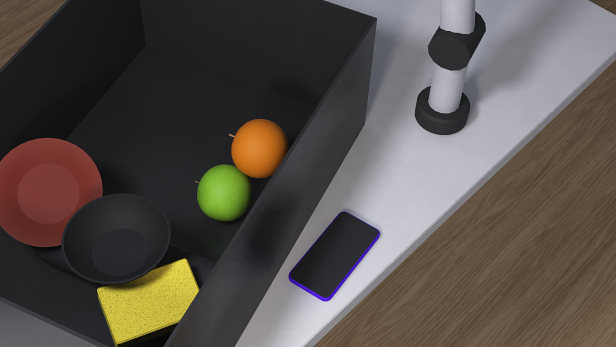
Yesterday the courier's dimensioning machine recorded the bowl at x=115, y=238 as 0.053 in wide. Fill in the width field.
About 5.1 in, going by the photo. Is 0.053 in a typo?
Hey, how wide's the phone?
It measures about 2.7 in.
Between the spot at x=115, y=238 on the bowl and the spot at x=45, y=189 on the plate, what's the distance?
My estimate is 5.1 in.
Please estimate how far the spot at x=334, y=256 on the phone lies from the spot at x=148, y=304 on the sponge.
I'd say 11.6 in.
